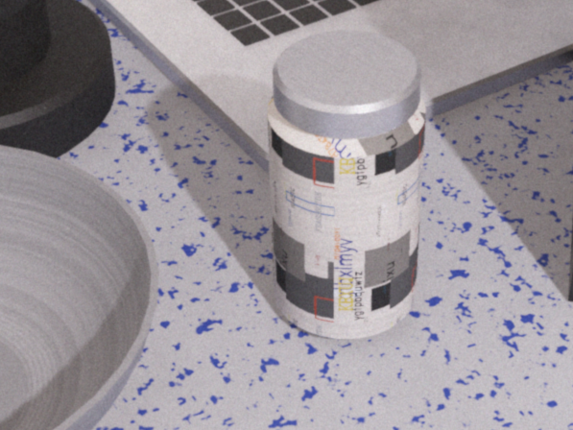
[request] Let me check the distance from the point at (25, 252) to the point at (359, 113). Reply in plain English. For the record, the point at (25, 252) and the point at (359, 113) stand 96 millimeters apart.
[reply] The Euclidean distance from the point at (25, 252) to the point at (359, 113) measures 96 millimeters.
